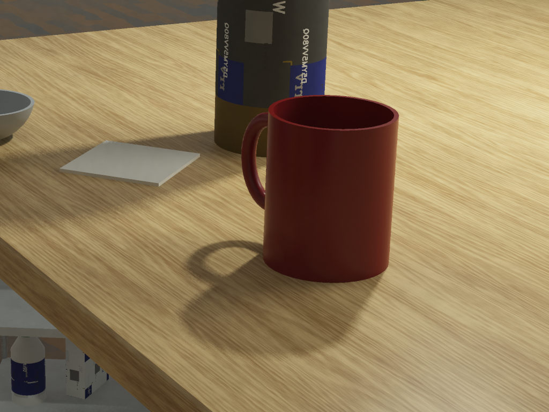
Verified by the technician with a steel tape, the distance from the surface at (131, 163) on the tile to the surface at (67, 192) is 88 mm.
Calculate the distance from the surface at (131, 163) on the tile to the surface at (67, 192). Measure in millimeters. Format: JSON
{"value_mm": 88}
